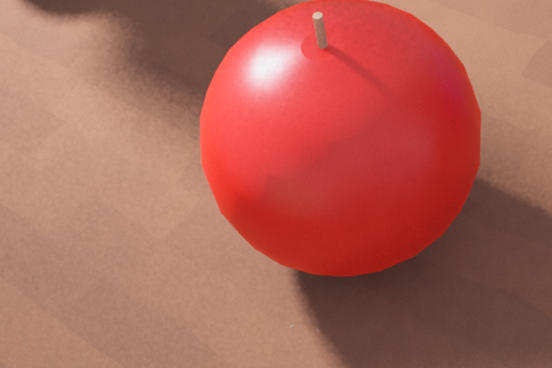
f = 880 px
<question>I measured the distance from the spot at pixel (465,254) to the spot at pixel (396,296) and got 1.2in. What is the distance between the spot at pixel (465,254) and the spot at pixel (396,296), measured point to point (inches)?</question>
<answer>1.2in</answer>
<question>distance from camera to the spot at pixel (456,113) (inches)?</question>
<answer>About 10.7in</answer>
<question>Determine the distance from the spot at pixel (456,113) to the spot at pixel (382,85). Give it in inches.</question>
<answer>About 1.1in</answer>
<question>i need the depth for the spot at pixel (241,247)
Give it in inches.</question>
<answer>About 13.4in</answer>
